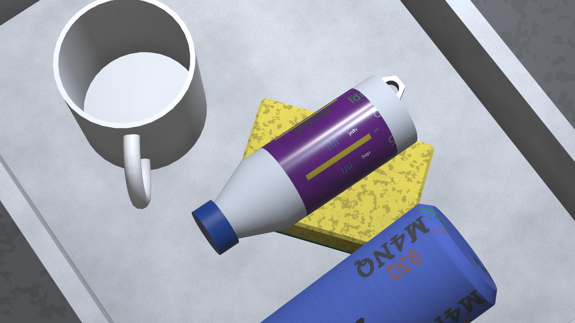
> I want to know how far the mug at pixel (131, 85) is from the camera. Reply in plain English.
The mug at pixel (131, 85) sits about 83.5 centimetres away.
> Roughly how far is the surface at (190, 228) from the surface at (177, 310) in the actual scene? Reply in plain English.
roughly 5.3 centimetres
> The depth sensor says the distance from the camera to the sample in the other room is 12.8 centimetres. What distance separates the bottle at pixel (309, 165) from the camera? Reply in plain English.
It's roughly 72.9 centimetres from the lens.
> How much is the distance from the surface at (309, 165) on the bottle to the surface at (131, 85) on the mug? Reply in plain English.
Roughly 16.4 centimetres in a straight line.
